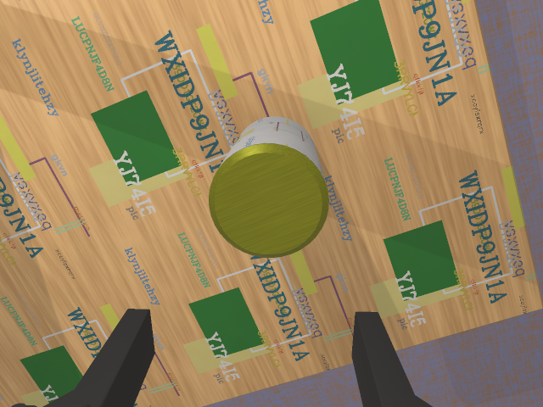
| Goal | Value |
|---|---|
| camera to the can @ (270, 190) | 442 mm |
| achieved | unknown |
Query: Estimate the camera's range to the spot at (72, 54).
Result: 324 mm
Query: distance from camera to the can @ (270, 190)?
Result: 225 mm
